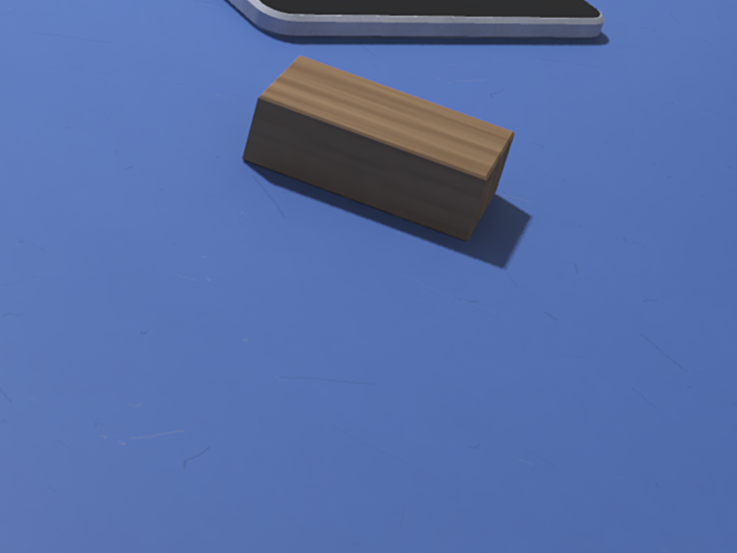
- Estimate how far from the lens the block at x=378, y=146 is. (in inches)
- ~22 inches
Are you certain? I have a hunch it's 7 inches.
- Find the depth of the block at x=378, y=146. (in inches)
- ~22 inches
